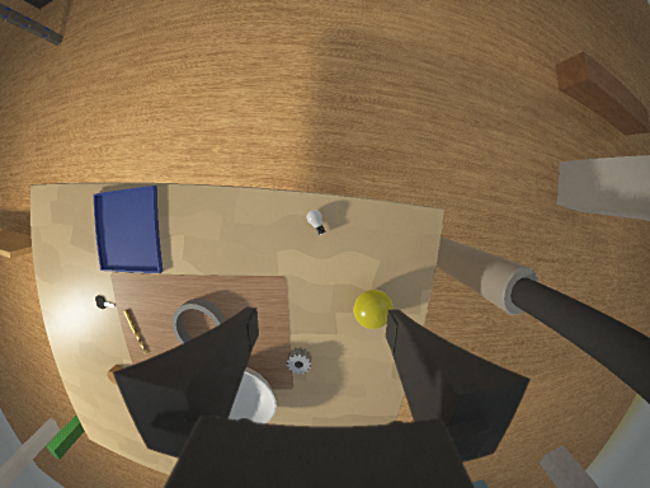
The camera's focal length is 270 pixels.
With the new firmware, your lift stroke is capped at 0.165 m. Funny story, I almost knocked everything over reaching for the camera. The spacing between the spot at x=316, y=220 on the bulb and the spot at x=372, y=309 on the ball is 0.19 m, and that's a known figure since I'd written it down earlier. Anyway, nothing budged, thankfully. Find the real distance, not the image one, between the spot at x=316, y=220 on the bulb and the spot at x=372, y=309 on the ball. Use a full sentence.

The segment joining the spot at x=316, y=220 on the bulb and the spot at x=372, y=309 on the ball has a length of 0.19 m.

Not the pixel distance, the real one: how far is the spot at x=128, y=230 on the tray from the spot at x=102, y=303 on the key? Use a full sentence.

A string stretched from the spot at x=128, y=230 on the tray to the spot at x=102, y=303 on the key would measure 0.232 m.

